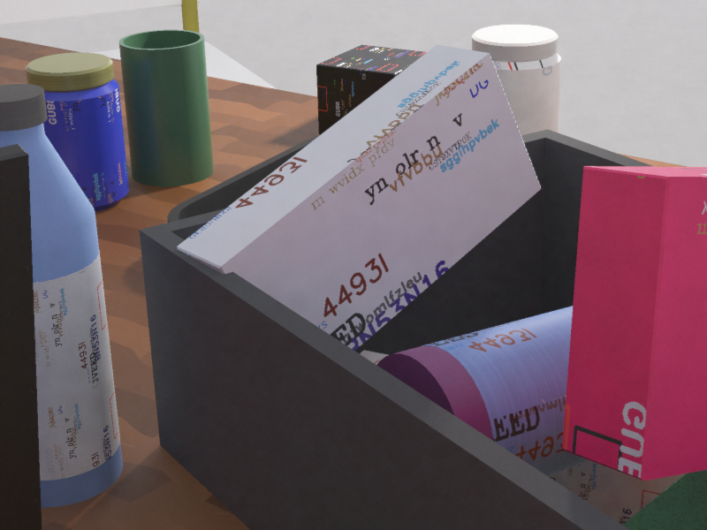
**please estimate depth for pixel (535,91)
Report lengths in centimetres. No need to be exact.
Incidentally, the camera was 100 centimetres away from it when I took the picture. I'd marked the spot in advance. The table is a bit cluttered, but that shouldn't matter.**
100

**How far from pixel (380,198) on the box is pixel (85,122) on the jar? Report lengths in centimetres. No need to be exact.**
39

